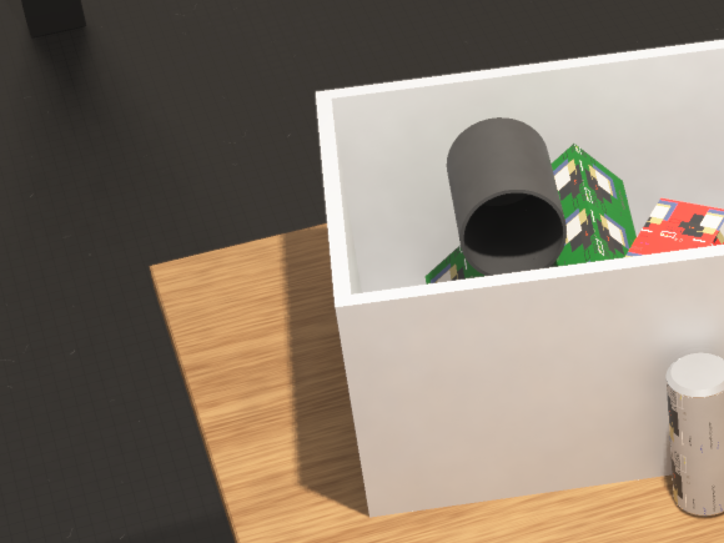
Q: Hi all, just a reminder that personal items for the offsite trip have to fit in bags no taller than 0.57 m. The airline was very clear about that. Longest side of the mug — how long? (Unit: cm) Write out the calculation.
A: Distance ≈ 207.7 cm
Edges: (492, 119), (520, 271)
Apparent size = √((520 - 492)² + (271 - 119)²) = 155 px
Focal length ≈ 2580 px
Physical size = distance × apparent size / focal length = 207.7 × 155 / 2580 = 12.5 cm
